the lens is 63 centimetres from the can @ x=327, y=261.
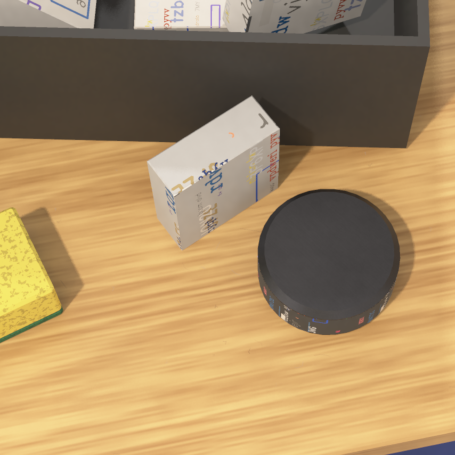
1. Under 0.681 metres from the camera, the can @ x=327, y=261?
Yep
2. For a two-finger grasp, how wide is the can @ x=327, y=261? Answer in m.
0.074 metres
